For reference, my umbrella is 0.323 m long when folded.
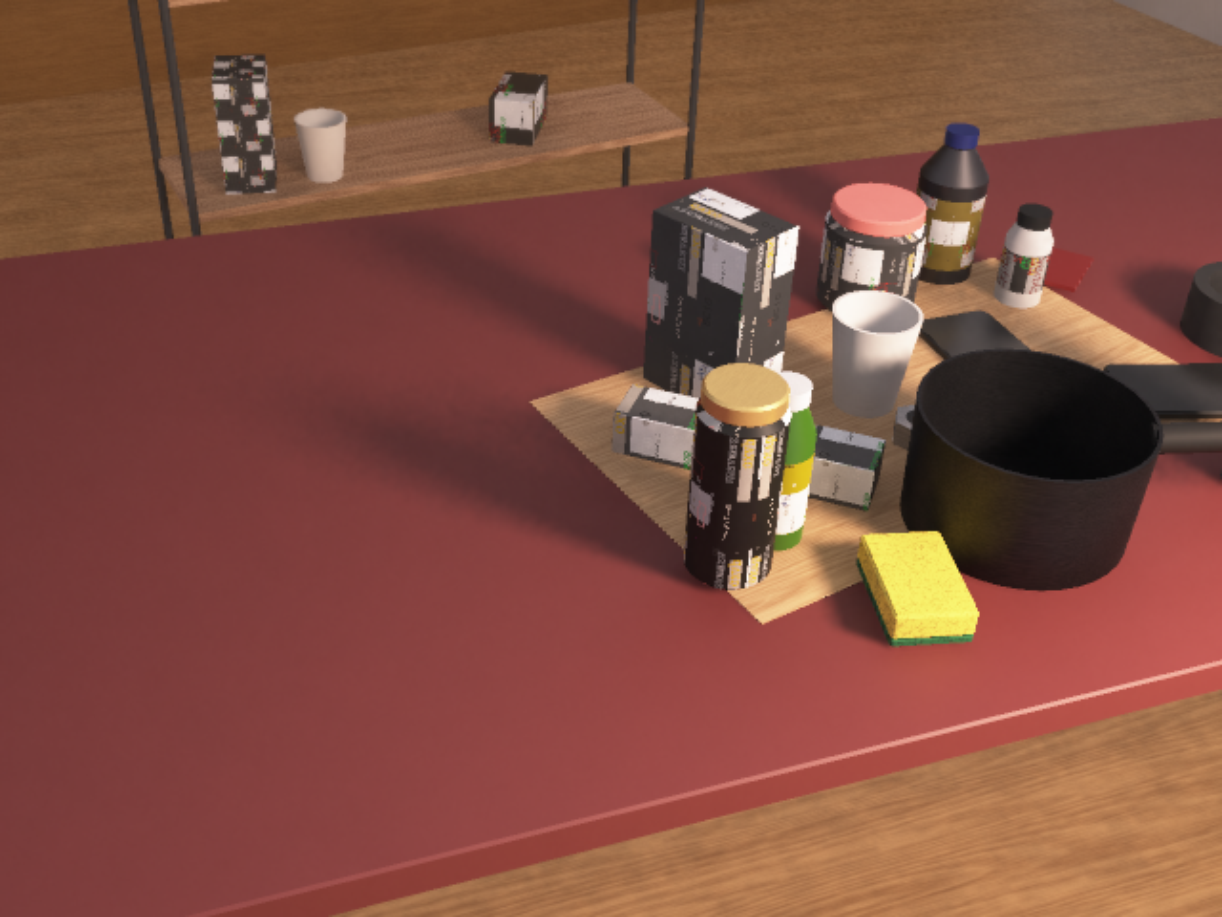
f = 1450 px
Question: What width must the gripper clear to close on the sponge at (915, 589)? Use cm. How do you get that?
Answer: Distance from the camera ~ 97.1 cm
Endpoints: (873, 605), (958, 571)
Size in pixels = sqrt((958 - 873)**2 + (605 - 571)**2) = 92 px
True size = distance from the camera * size in pixels / focal length = 97.1 * 92 / 1450 = 6.2 cm
